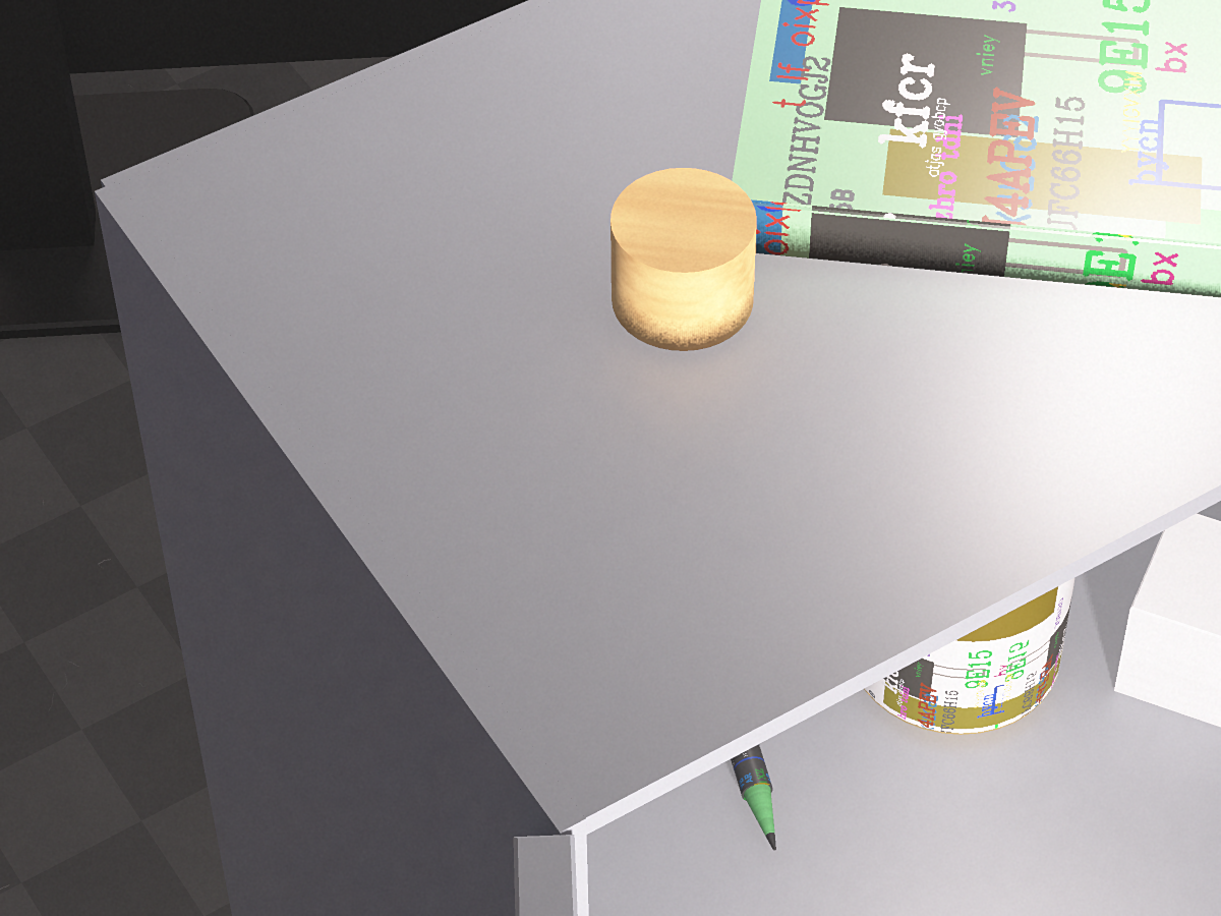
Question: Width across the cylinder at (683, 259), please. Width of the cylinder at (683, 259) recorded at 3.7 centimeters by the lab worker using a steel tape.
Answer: 3.7 centimeters.

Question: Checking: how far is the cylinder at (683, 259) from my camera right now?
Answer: ~80.2 centimeters.

